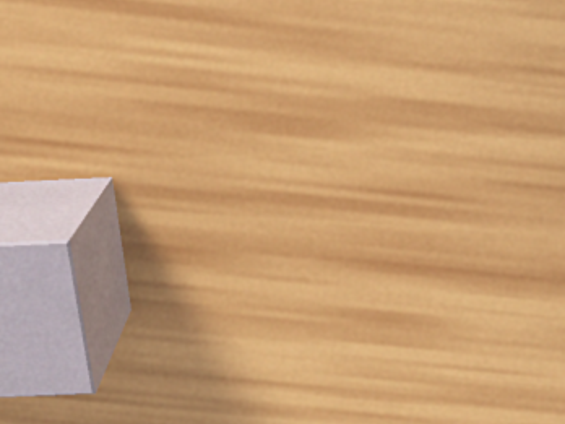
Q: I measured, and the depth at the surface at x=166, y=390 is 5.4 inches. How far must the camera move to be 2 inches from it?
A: That would be 3.4 inches.
